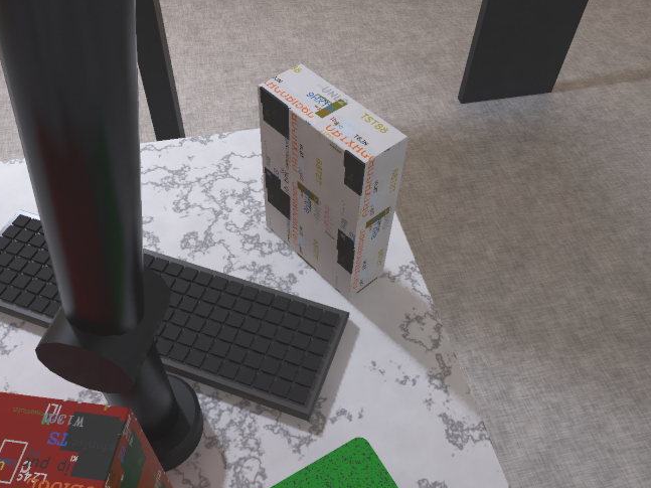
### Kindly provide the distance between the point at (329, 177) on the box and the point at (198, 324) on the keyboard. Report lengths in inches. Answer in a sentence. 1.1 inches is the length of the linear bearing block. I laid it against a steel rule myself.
Measured in 3D, the distance from the point at (329, 177) on the box to the point at (198, 324) on the keyboard is 8.5 inches.

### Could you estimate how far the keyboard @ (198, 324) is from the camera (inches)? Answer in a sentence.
The z-distance from the camera to the keyboard @ (198, 324) is 24.8 inches.

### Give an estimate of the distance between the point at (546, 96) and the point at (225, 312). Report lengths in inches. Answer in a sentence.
Taking depth into account, the point at (546, 96) and the point at (225, 312) are 77.1 inches apart.

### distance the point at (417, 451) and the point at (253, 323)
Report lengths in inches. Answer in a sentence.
The straight-line distance between the point at (417, 451) and the point at (253, 323) is 8.4 inches.

